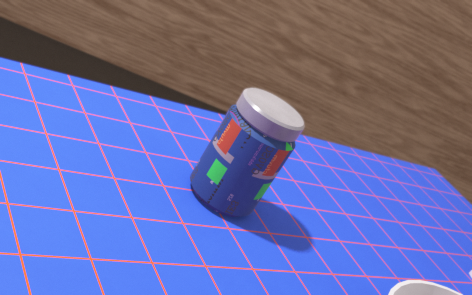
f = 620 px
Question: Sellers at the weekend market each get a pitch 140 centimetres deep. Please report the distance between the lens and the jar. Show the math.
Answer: True size ≈ 6.0 cm
Endpoints: (215, 133), (277, 174)
Size in pixels = sqrt((277 - 215)^2 + (174 - 133)^2) = 74 px
Depth = focal length * true size / size in pixels = 620 * 6.0 / 74 = 50.3 cm
